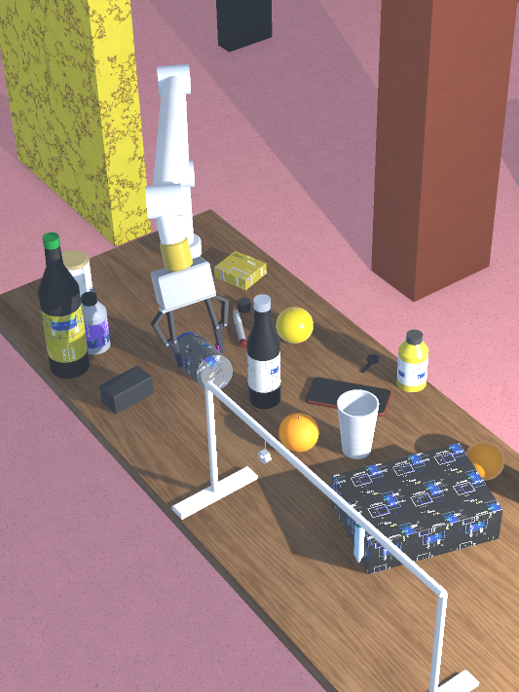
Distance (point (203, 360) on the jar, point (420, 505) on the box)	0.44 meters.
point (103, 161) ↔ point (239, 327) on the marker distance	1.43 meters.
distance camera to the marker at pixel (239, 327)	2.66 meters.
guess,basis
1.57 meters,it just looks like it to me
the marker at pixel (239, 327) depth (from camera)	2.66 meters.
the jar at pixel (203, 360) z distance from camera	2.31 meters.
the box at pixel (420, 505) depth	2.19 meters.
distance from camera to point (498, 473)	2.31 meters.
